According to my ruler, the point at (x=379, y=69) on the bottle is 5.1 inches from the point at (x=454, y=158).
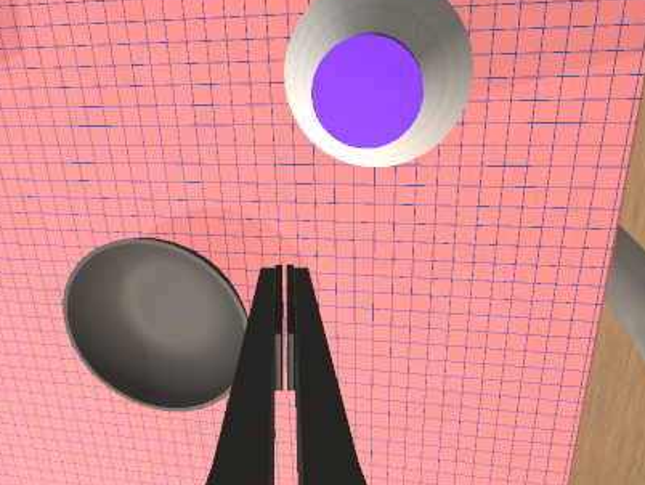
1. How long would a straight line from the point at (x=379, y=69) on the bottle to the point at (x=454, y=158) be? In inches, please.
According to the information above, 5.1 inches.
